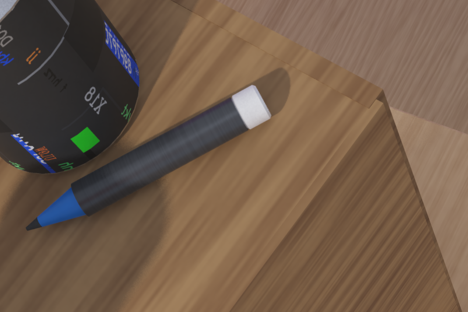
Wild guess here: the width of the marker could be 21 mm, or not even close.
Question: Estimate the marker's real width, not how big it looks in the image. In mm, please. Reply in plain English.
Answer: Close to 15 mm.

